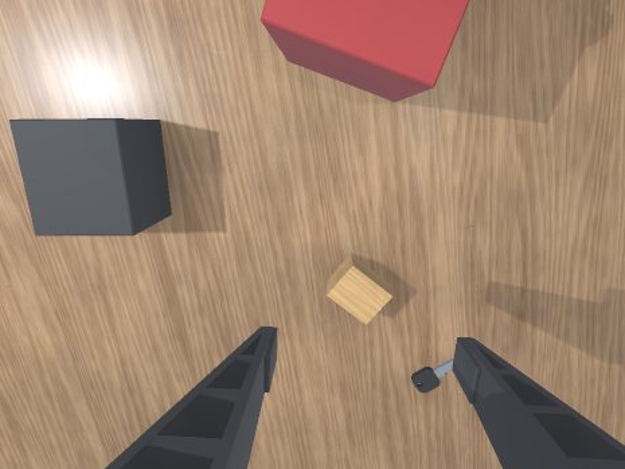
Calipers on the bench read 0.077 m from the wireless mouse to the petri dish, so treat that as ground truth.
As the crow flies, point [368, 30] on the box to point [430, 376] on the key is 0.244 m.
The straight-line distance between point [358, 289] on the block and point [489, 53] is 0.165 m.
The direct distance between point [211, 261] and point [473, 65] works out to 0.213 m.
